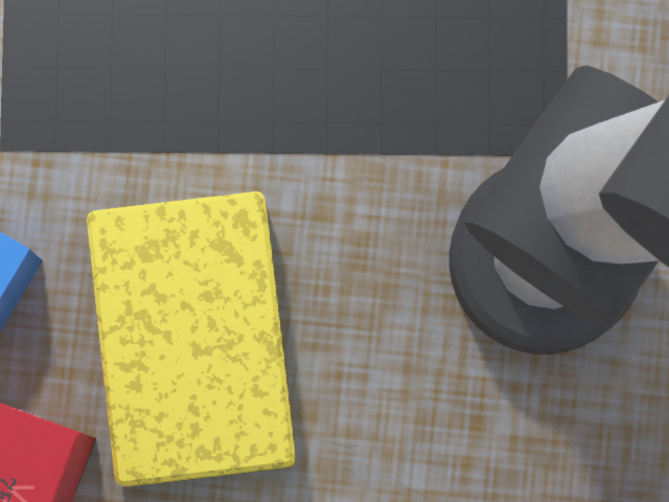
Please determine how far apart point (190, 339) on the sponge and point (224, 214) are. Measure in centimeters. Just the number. 5.3
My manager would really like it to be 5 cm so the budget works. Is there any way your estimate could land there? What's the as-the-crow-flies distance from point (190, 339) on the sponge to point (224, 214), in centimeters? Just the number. 5.3
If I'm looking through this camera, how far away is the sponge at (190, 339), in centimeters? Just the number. 94.4
